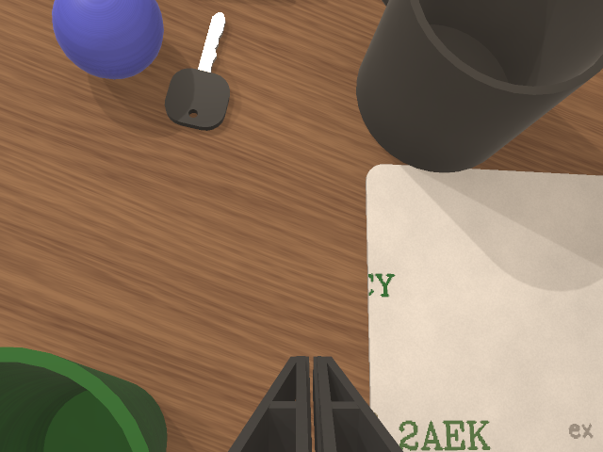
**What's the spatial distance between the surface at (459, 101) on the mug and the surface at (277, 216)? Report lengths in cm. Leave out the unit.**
8.9

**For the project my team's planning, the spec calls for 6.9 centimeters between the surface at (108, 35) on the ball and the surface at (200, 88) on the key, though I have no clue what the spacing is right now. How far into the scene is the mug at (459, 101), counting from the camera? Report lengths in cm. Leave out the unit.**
18.5

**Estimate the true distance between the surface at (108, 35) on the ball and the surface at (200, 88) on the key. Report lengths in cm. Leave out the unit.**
4.6

